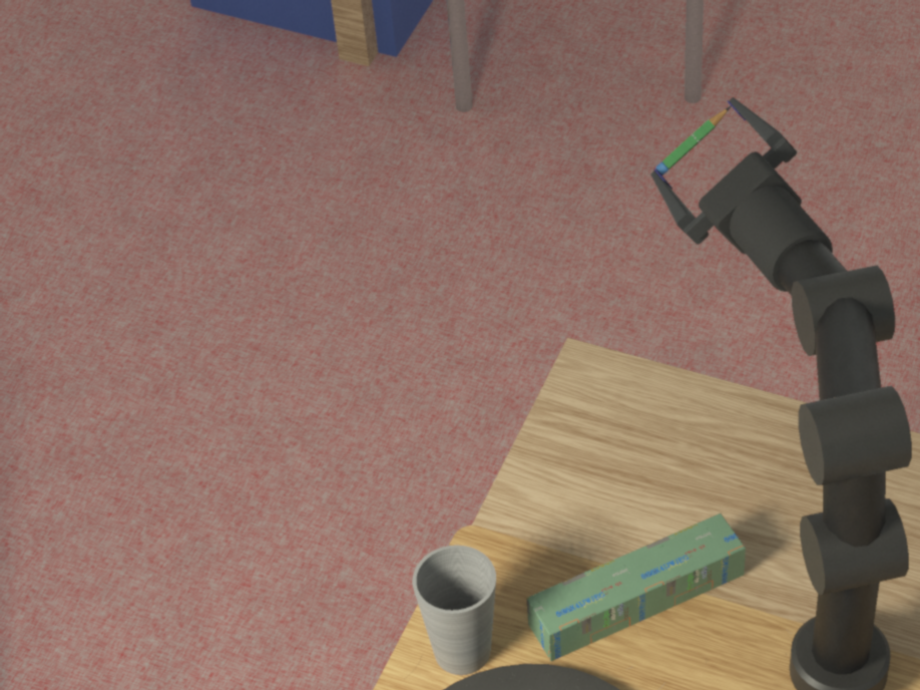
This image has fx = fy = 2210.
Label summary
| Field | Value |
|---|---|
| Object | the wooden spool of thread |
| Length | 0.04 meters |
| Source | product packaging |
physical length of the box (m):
0.2
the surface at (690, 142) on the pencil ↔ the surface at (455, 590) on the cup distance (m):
0.47
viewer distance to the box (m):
1.9
